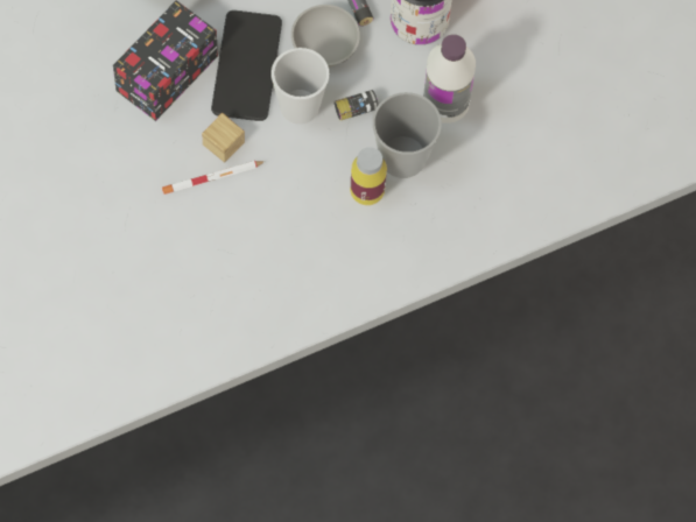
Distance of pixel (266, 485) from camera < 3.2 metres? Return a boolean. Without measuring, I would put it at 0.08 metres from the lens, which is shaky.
false
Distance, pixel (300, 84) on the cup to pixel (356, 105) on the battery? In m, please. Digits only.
0.08
